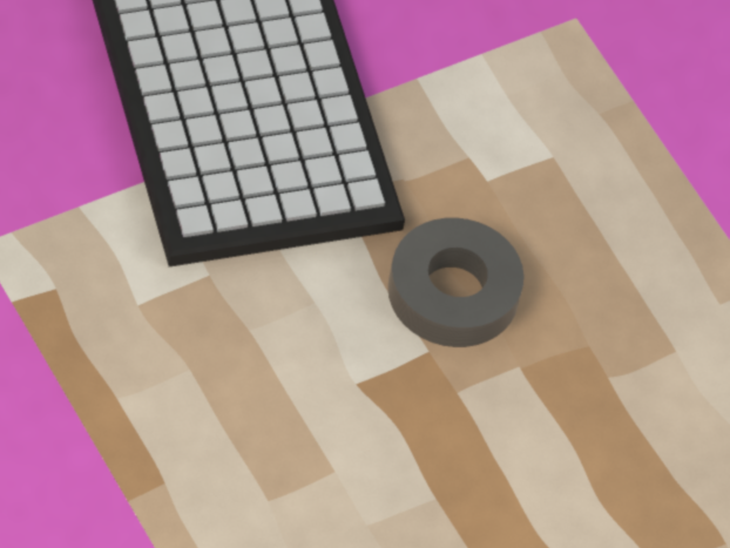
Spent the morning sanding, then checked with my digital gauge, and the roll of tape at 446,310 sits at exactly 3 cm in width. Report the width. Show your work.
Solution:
Physical size ≈ 3.0 cm (your figure)
So the width is 3.0 cm.
